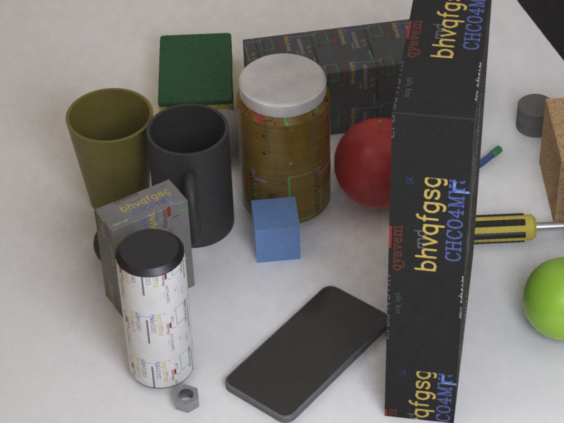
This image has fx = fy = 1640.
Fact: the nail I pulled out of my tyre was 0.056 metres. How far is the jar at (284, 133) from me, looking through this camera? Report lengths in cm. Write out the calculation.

Physical span ≈ 12.5 cm
Edge pixels: (282, 53), (284, 197)
Span in the image = √((284 − 282)² + (197 − 53)²) = 144 px
Depth = focal length × physical span / span in the image = 1640 × 12.5 / 144 = 142.4 cm
